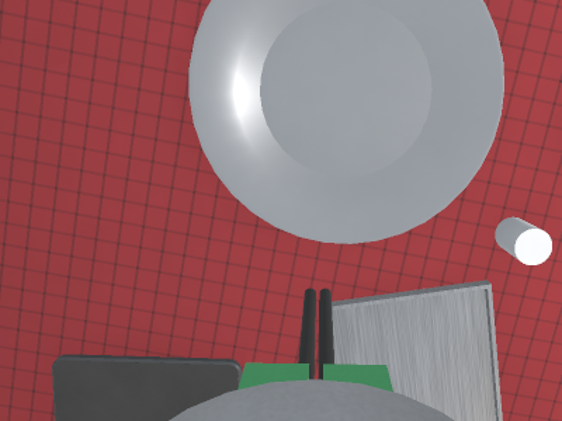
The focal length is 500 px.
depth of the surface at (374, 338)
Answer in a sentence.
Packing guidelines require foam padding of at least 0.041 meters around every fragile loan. The camera is separated from the surface at (374, 338) by 0.414 meters.
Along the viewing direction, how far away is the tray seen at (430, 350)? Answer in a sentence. The tray seen at (430, 350) has a depth from the camera of 0.413 meters.
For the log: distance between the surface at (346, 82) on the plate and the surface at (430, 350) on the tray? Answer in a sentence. The surface at (346, 82) on the plate and the surface at (430, 350) on the tray are 0.23 meters apart.
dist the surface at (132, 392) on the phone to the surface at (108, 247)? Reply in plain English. Straight-line distance, the surface at (132, 392) on the phone to the surface at (108, 247): 0.121 meters.
